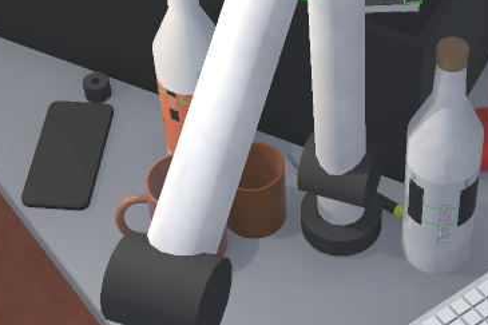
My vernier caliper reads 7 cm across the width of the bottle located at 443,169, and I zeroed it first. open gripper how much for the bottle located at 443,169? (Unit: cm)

7 cm

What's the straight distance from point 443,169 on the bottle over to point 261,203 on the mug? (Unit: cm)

roughly 22 cm

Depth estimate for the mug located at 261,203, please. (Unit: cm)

roughly 140 cm

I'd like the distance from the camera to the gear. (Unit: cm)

roughly 155 cm

